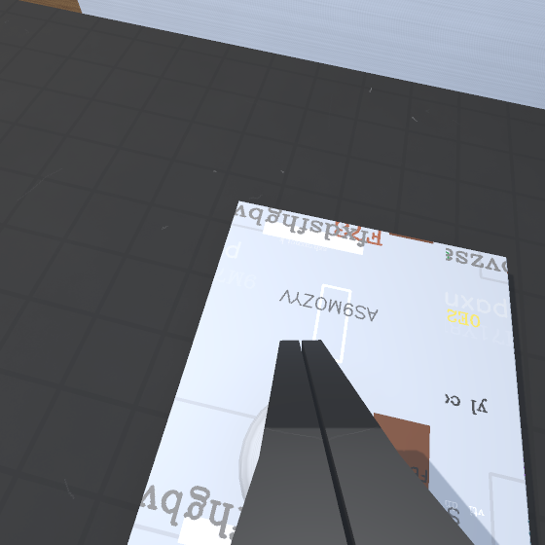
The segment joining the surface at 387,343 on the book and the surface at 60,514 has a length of 17.6 cm.
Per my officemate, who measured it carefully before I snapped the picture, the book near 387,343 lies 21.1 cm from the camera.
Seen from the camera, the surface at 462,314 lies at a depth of 22.1 cm.
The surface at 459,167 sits 29.6 cm from the camera.
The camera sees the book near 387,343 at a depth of 21.1 cm.
